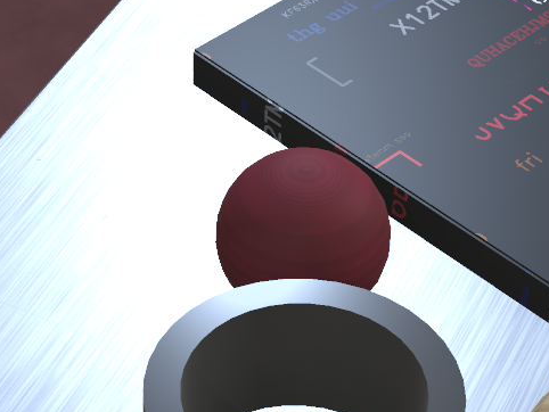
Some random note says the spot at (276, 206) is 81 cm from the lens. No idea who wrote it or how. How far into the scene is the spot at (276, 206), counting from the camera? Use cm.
67.1 cm
